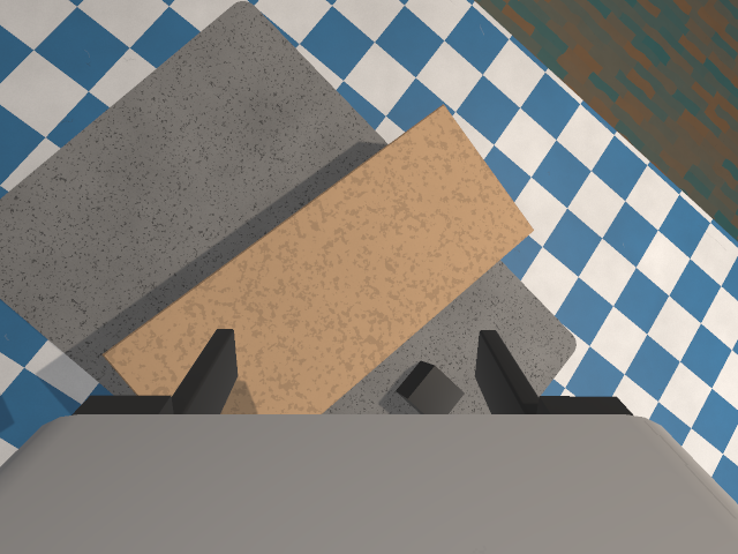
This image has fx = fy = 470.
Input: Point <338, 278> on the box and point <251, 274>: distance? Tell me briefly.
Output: About 1.6 inches.
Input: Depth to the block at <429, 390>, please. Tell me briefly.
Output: Looks like 11 inches.
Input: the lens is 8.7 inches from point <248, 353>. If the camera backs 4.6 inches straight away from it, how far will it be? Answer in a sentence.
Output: That would be 13.3 inches.
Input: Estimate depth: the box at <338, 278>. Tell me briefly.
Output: 9.2 inches.
